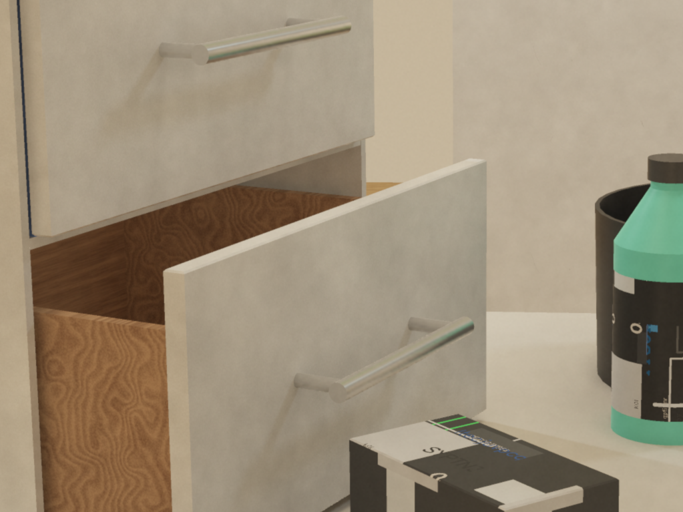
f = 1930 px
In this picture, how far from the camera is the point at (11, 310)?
95 cm.
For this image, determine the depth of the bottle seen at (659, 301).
115 cm.
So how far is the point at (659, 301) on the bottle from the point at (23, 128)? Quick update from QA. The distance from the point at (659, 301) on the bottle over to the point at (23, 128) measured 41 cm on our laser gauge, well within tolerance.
41 cm.
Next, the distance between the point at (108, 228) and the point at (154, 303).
6 cm.
